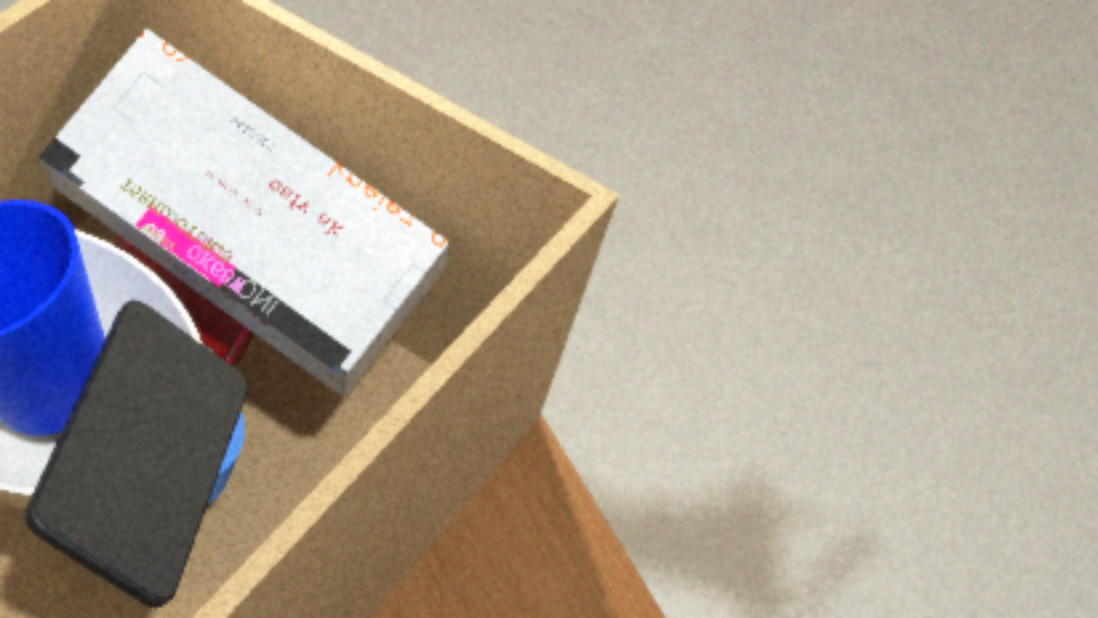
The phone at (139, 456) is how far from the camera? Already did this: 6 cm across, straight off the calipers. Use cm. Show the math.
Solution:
Real span = 6.0 cm (given)
Endpoints: (70, 418), (212, 485)
Span in the image = sqrt((212 - 70)**2 + (485 - 418)**2) = 157 px
Focal length ~ 1570 px
Depth = focal length * real span / span in the image = 1570 * 6.0 / 157 = 60.0 cm
